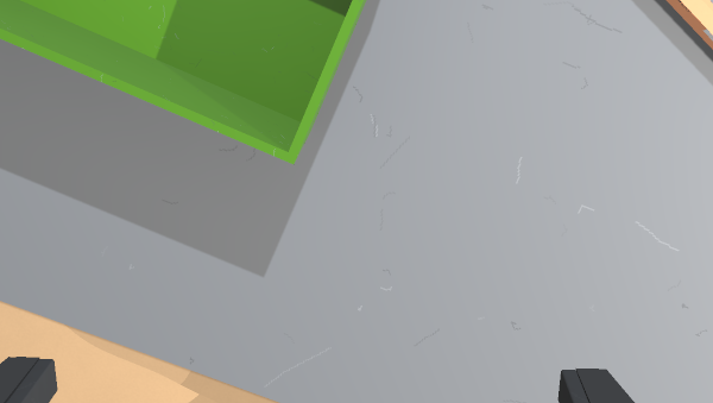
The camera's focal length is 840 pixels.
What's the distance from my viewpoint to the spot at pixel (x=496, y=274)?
24.8 cm
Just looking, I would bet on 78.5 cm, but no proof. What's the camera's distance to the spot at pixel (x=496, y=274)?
24.8 cm
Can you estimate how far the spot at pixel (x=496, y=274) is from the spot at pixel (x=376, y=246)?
3.7 cm
